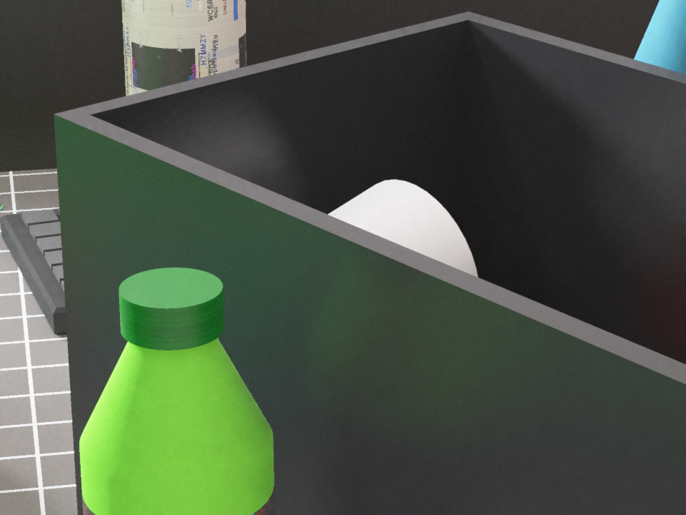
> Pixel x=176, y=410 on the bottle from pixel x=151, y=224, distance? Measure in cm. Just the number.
11
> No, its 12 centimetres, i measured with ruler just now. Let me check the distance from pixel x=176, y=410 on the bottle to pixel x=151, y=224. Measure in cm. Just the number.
12
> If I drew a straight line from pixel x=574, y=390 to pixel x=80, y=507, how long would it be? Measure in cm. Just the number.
30.6
